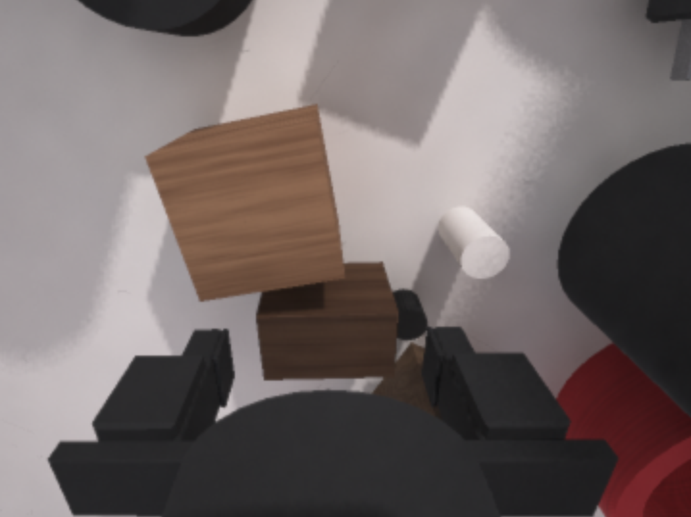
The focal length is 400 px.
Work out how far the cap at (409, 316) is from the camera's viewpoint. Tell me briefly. Its depth is about 16 cm.
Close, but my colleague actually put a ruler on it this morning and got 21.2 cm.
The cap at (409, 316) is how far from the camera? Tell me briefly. That's 21.2 cm.
